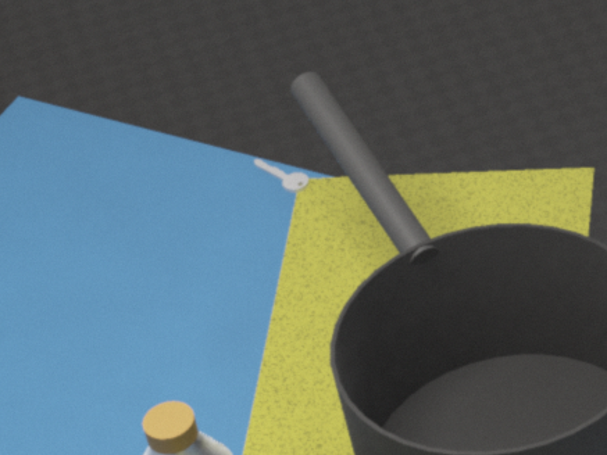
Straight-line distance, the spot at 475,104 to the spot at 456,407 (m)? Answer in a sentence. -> The distance is about 1.24m.
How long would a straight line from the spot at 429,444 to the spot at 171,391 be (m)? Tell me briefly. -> Somewhere around 0.19m.
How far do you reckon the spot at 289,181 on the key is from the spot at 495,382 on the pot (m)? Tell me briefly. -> 0.27m or so.
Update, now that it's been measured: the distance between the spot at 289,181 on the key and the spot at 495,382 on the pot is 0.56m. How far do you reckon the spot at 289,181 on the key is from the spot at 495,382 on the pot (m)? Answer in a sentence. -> I'll go with the given 0.56m.
